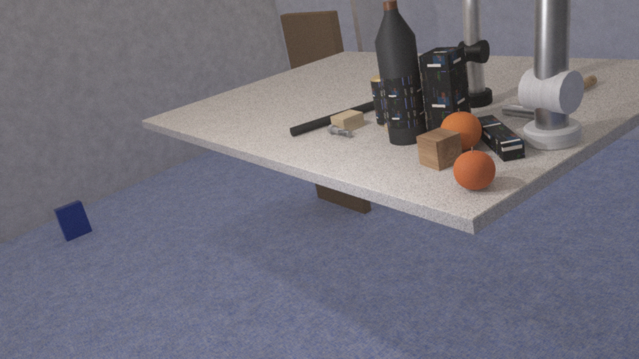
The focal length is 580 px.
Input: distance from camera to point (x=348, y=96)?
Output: approximately 70.5 in
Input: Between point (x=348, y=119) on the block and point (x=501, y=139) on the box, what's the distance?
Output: approximately 17.4 in
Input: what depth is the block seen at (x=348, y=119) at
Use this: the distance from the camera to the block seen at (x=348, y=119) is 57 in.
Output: 57 in
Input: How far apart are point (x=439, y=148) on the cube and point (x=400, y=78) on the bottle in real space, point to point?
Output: approximately 8.2 in
